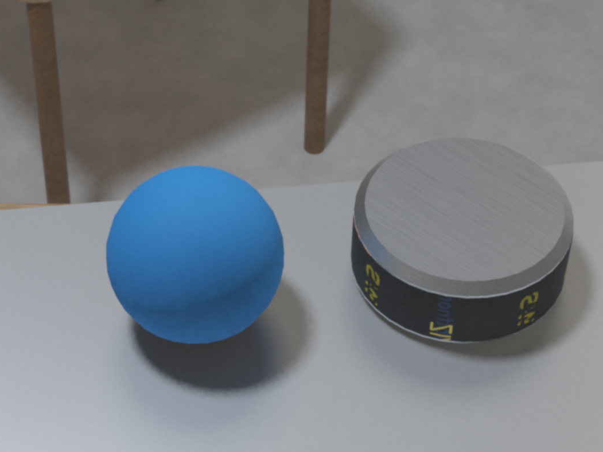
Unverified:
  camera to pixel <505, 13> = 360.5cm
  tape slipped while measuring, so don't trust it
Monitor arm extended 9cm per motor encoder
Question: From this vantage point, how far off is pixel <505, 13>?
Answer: approximately 268.5cm

